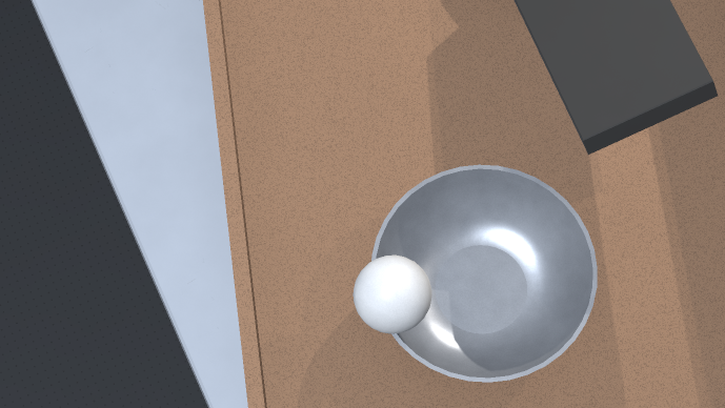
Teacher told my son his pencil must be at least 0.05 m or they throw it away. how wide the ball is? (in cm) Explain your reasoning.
Depth: about 153.4 cm
Edge pixels: (354, 294), (430, 294)
Span in the image = 430 - 354 = 76 px
Focal length: about 2340 px
Physical span = depth * span in the image / focal length = 153.4 * 76 / 2340 = 5.0 cm
